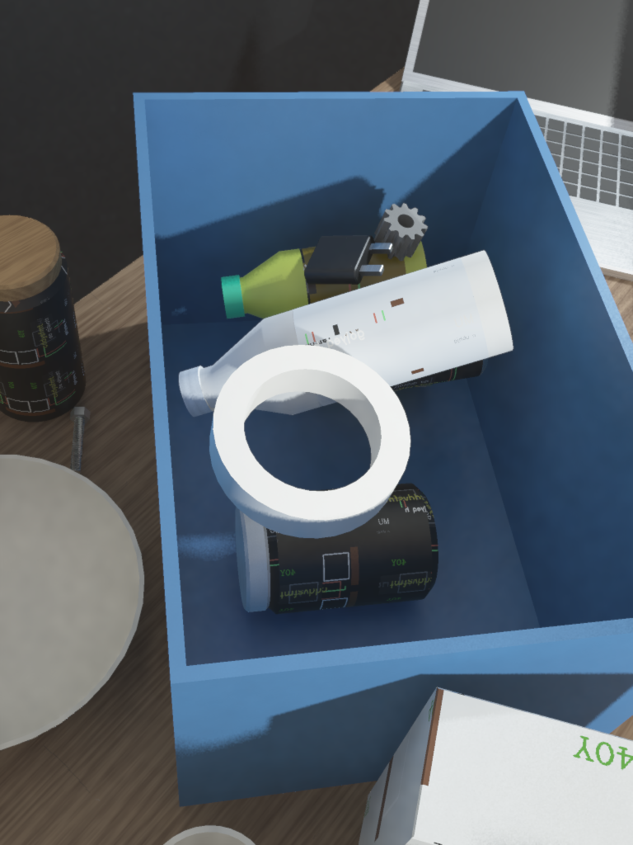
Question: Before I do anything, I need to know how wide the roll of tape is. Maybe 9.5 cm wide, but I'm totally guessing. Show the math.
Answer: Depth ≈ 49.9 cm
Edges: (212, 422), (406, 461)
Apparent size = √((406 - 212)² + (461 - 422)²) = 198 px
Focal length ≈ 930 px
Physical size = depth × apparent size / focal length = 49.9 × 198 / 930 = 10.6 cm
